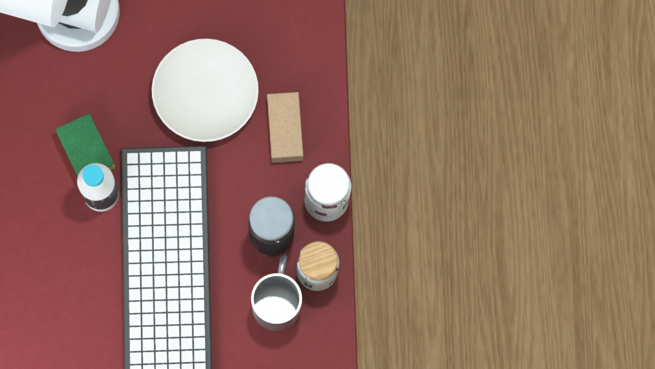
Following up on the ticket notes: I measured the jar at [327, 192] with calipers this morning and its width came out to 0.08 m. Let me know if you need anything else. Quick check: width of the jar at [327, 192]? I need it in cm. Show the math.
True size ≈ 8.0 cm (as stated)
No estimate is needed, so the answer is 8.0 cm.
